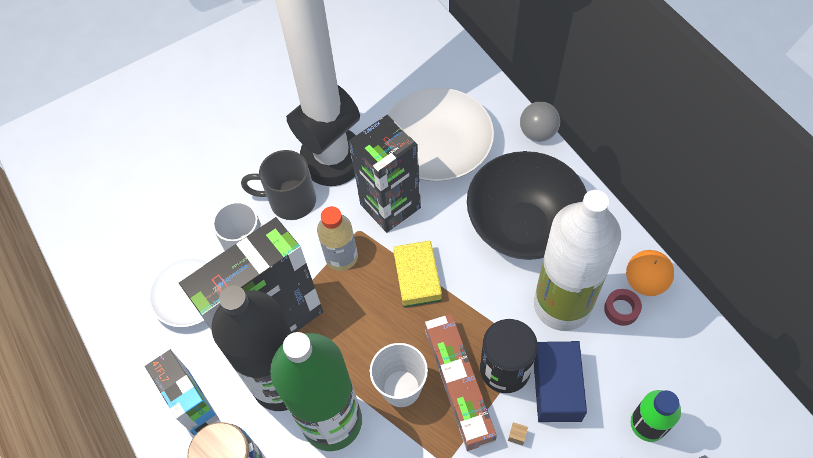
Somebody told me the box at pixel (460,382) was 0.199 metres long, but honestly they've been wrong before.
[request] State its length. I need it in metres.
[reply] roughly 0.193 metres
